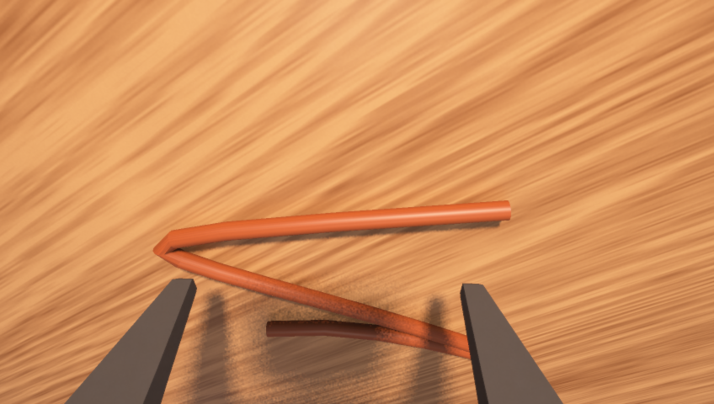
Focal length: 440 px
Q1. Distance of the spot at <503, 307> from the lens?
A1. Approximately 18.8 centimetres.

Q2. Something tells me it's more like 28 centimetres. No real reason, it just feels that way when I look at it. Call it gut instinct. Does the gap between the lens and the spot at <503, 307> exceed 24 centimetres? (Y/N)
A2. N

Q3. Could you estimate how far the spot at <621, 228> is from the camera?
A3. I'd say 15.7 centimetres.

